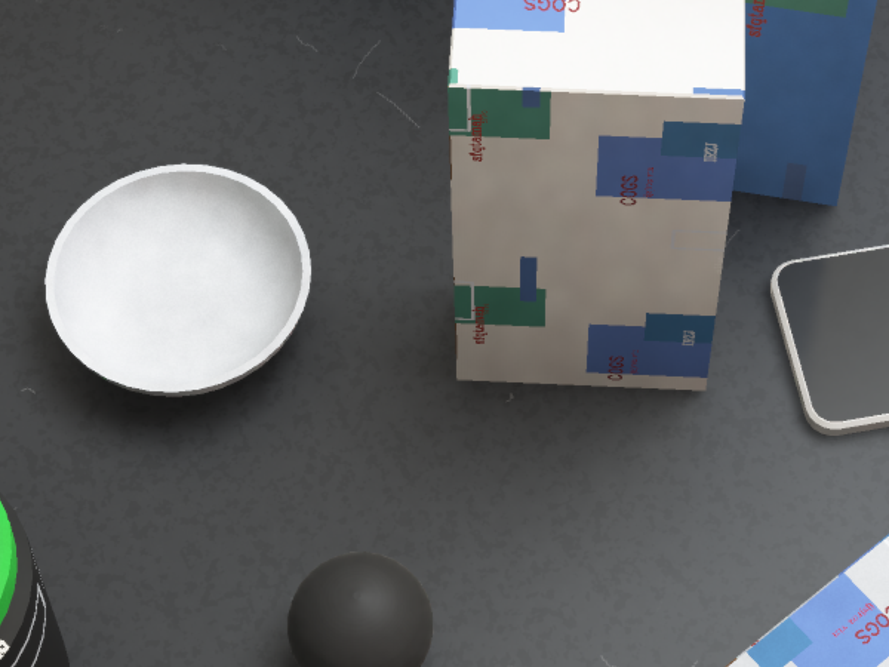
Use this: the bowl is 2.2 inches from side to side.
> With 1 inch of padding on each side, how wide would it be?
4.2 inches
